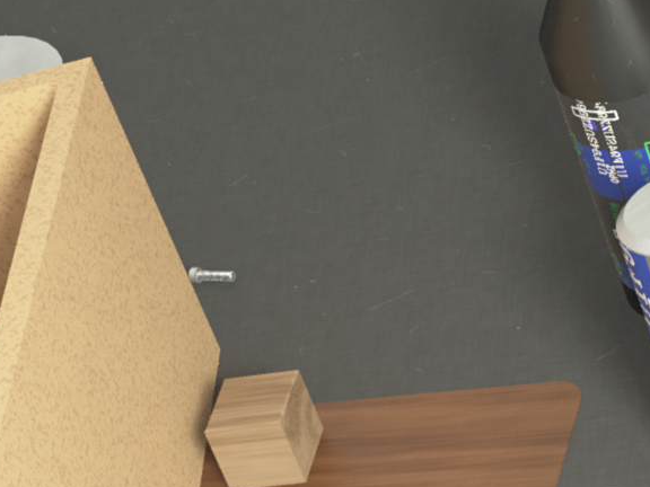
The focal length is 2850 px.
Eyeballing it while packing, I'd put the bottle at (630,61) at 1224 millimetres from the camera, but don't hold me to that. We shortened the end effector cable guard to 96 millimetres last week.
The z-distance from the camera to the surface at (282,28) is 1592 millimetres.
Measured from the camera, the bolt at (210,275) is 1400 millimetres away.
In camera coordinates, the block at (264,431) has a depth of 1234 millimetres.
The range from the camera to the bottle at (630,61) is 1177 millimetres.
